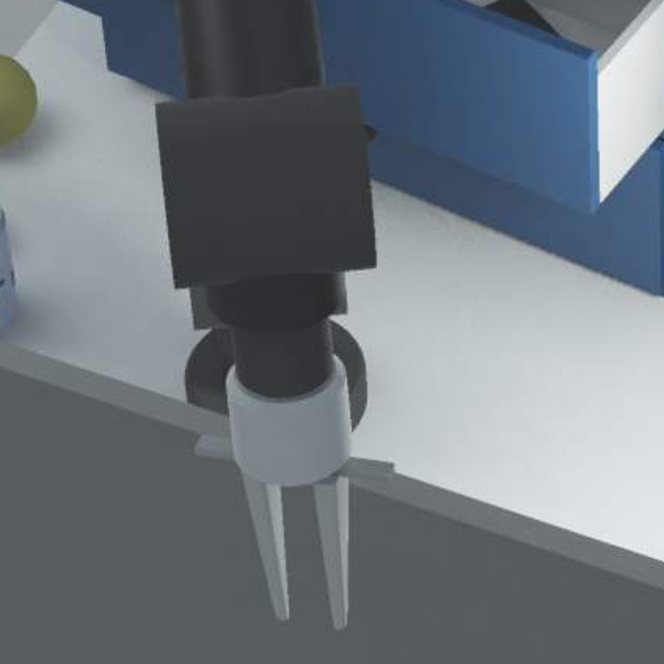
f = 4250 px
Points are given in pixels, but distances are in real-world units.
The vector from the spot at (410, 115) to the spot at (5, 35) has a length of 1.38 m.
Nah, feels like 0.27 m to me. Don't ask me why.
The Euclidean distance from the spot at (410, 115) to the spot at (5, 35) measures 1.38 m.
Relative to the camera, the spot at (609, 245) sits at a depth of 3.12 m.
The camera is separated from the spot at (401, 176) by 3.21 m.
